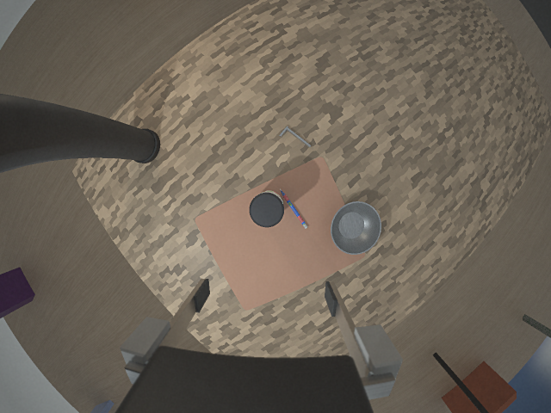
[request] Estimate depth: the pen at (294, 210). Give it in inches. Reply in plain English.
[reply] About 22.1 inches.
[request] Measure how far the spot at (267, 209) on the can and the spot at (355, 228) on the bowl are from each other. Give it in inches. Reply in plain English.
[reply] They're about 9.8 inches apart.
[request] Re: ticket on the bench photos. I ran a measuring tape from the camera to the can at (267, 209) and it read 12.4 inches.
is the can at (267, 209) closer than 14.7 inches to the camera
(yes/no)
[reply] Yes.
